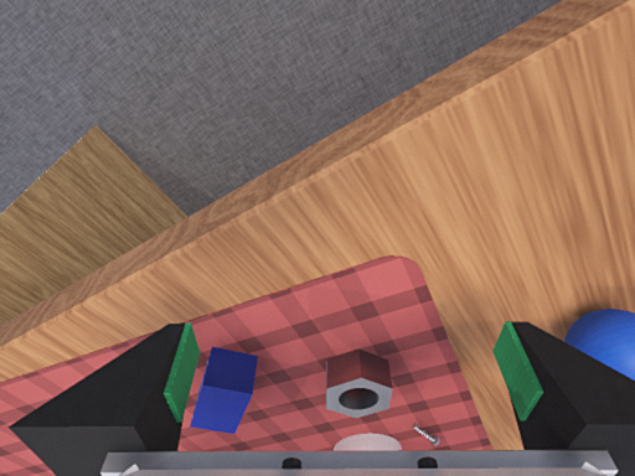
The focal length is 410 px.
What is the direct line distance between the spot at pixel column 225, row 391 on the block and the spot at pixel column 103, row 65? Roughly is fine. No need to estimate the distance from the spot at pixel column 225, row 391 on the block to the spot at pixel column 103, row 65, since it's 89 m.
89 m can't be right. It looks like about 89 cm.
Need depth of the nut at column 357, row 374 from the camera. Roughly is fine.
Around 20 cm
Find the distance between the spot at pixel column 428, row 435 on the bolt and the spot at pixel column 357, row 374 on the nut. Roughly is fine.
Around 10 cm
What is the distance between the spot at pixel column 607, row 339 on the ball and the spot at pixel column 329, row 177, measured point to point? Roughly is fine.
Around 13 cm
